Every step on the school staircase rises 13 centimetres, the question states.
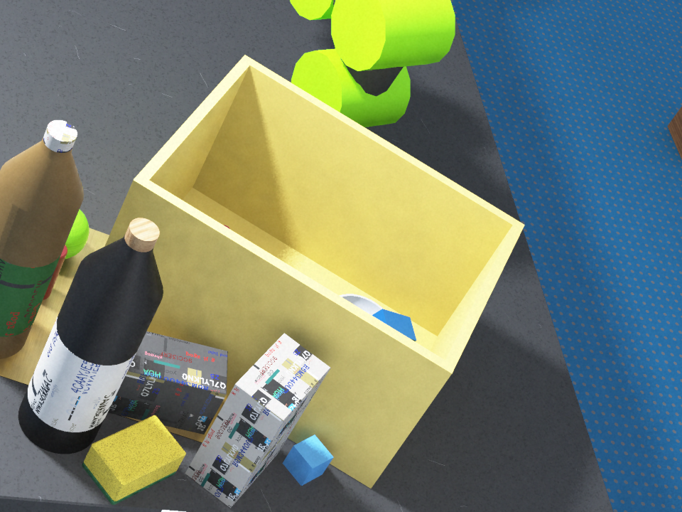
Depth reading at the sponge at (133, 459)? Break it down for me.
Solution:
Actual size ~ 9.8 cm
Opposite edges: (92, 479), (174, 438)
Apparent size = sqrt((174 - 92)**2 + (479 - 438)**2) = 92 px
Focal length ~ 1540 px
Depth = focal length * actual size / apparent size = 1540 * 9.8 / 92 = 164.0 cm
